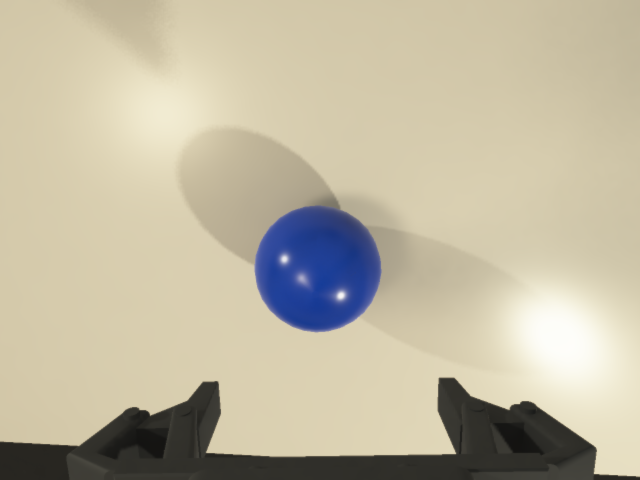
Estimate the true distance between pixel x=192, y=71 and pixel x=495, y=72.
162 millimetres

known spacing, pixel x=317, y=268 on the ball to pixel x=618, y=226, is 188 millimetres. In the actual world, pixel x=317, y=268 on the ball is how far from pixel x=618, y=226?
188 millimetres

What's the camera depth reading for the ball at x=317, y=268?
213 millimetres

